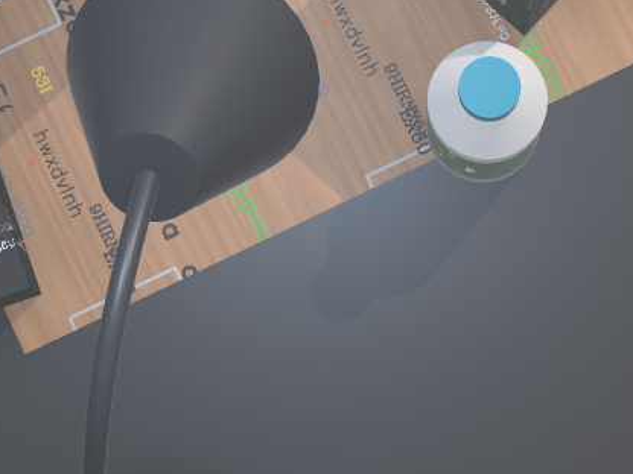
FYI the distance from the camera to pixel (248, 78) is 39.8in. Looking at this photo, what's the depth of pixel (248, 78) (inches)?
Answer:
39.8in
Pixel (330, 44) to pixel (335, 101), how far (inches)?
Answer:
about 1.2in
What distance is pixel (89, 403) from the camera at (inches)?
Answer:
about 37.9in
